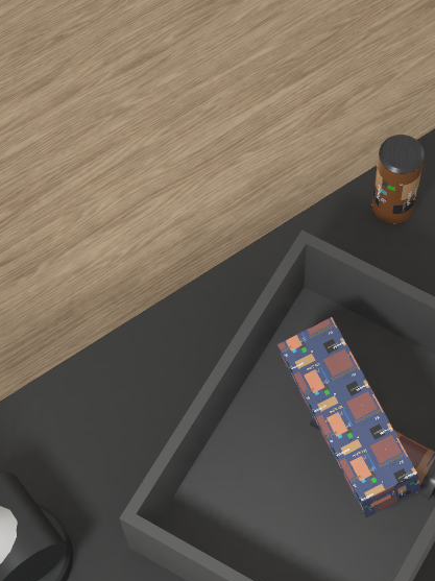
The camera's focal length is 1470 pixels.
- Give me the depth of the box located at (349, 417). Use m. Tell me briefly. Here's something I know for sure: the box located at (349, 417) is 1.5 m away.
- The answer is 1.5 m.
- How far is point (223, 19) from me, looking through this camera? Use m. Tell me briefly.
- Depth: 2.62 m.
